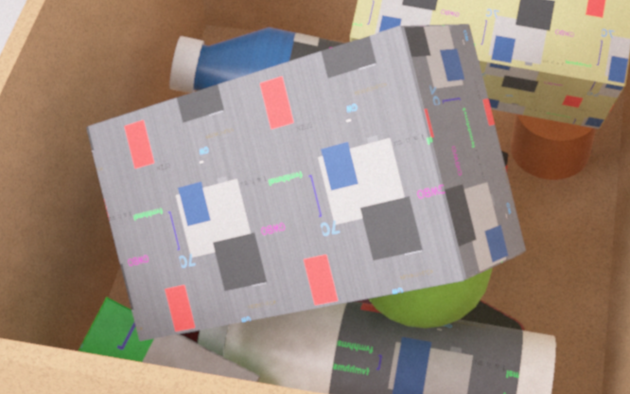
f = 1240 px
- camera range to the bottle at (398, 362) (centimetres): 57.6
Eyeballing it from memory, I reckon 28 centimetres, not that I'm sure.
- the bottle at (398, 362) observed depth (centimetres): 57.6
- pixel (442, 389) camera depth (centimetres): 57.2
